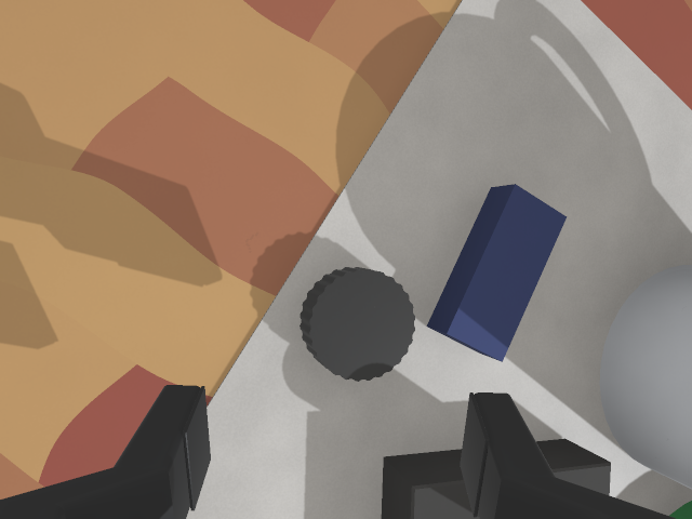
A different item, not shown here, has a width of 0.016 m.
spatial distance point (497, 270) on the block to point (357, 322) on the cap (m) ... 0.05
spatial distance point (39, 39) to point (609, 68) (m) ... 0.2
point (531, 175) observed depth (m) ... 0.21
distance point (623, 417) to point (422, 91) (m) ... 0.15
